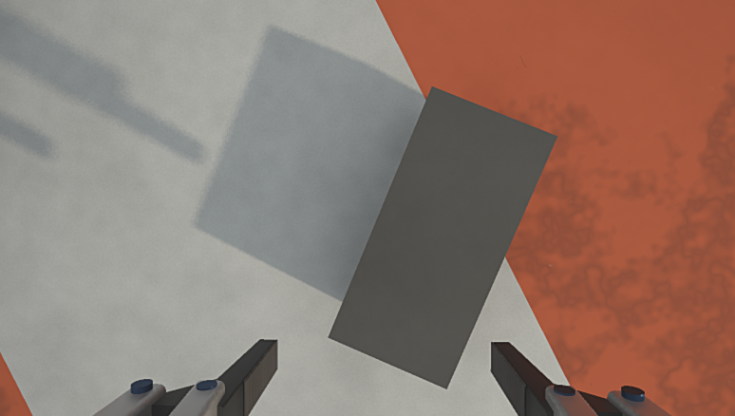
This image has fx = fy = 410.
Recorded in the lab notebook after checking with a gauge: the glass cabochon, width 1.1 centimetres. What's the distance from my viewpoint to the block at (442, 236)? about 16.7 centimetres
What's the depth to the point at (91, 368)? about 23.9 centimetres
